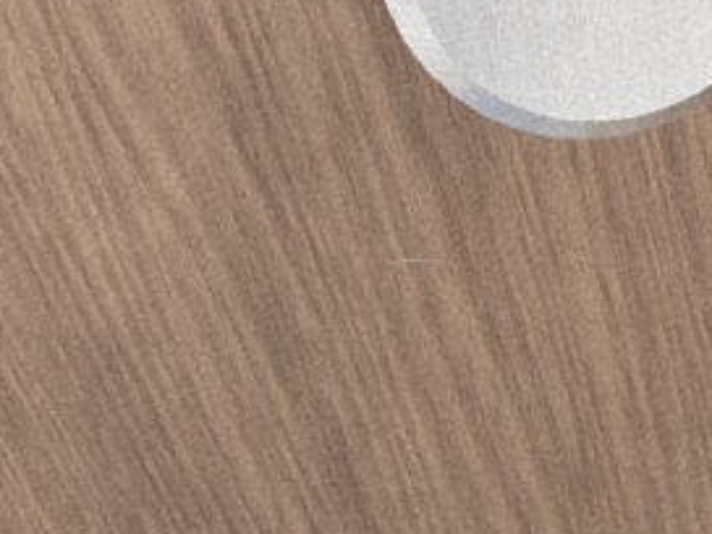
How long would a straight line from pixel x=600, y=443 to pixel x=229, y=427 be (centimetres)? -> about 11.3 cm
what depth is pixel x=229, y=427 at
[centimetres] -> about 32.6 cm
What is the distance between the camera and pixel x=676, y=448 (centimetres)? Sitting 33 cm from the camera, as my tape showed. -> 33 cm
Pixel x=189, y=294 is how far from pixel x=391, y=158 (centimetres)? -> about 7 cm
